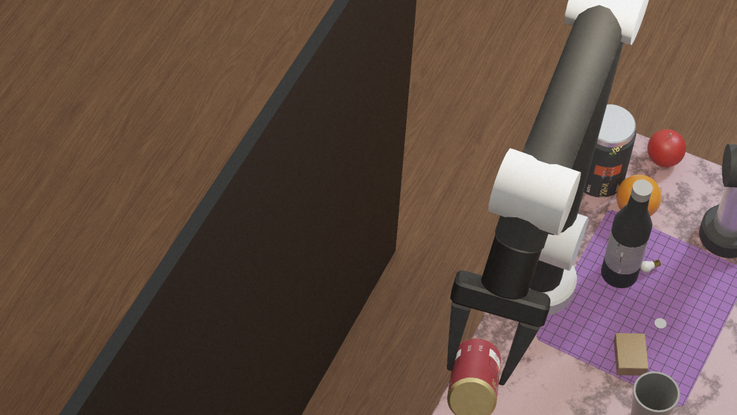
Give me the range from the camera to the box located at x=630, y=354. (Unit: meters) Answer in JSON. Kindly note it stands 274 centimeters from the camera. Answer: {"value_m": 2.74}
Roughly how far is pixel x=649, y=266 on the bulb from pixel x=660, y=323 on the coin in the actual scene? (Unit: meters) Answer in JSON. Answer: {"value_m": 0.1}
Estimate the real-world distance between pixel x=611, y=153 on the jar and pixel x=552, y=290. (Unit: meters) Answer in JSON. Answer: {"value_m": 0.24}
